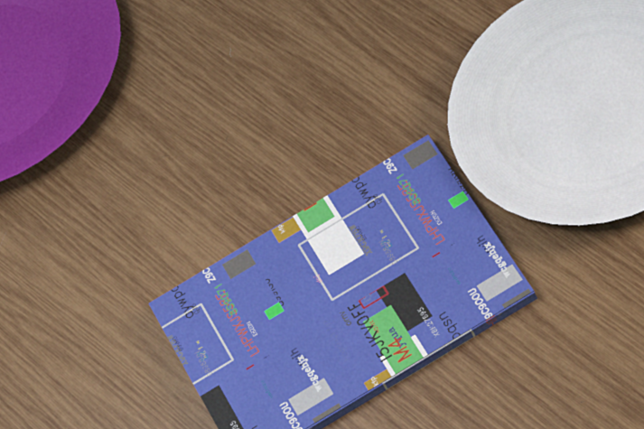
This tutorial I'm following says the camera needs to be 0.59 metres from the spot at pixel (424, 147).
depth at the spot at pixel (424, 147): 1.97 metres
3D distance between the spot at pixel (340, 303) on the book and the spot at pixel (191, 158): 0.19 metres
